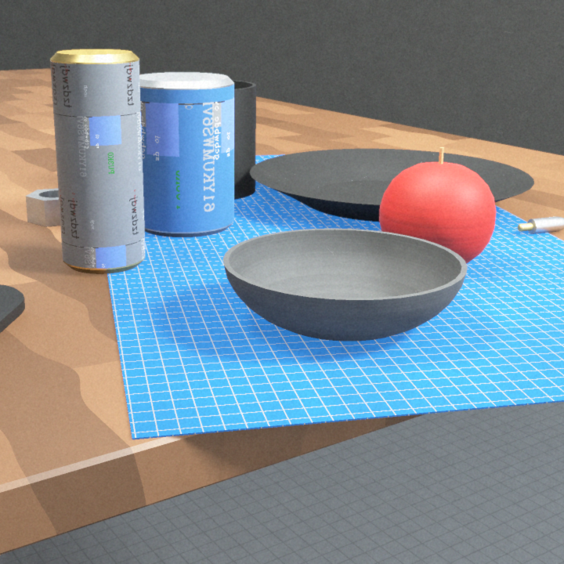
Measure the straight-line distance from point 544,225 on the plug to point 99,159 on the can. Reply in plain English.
Around 329 millimetres, point to point.

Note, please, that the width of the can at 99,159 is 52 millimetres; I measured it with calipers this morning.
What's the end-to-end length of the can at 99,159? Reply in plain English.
It's 136 millimetres long.

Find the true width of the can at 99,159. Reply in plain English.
52 millimetres

